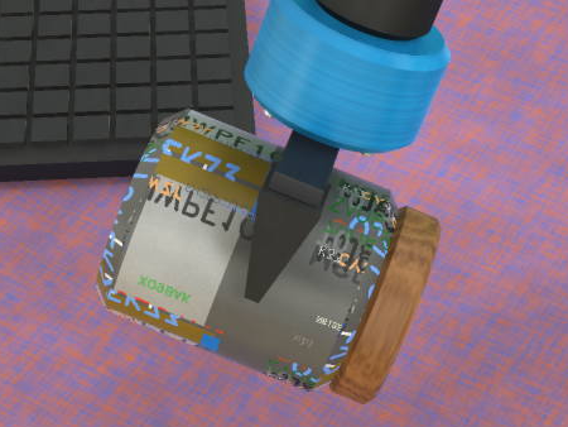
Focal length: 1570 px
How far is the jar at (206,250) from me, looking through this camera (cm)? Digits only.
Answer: 48.9
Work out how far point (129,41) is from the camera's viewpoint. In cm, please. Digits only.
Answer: 75.8
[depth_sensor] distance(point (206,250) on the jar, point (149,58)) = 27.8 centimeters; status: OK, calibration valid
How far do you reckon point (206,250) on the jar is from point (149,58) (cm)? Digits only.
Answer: 27.8
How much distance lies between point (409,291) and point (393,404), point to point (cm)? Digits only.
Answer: 14.1
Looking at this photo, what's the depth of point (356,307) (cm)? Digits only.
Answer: 49.1
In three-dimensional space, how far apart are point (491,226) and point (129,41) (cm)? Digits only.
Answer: 19.9
